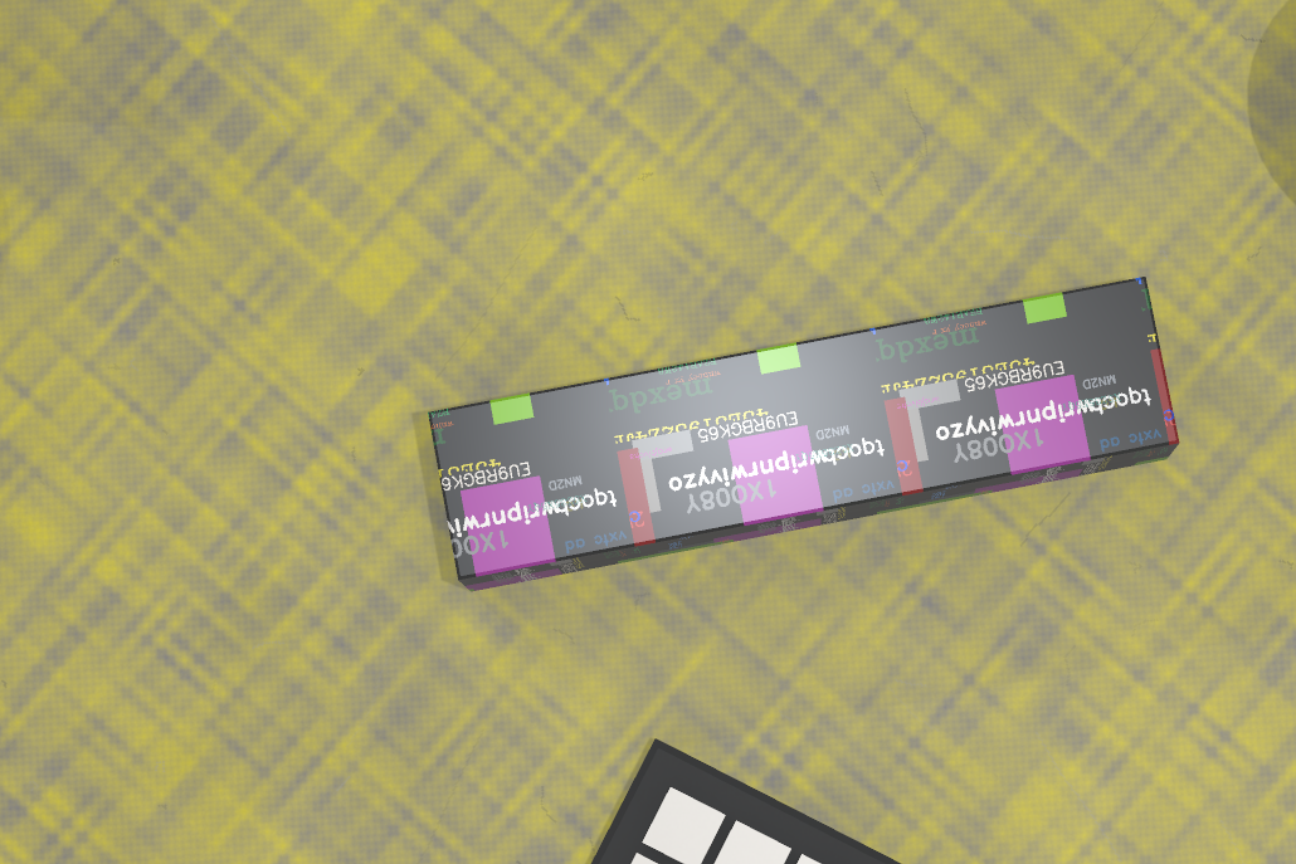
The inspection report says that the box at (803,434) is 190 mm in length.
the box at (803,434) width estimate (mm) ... 48
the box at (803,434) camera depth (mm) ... 1022
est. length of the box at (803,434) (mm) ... 190
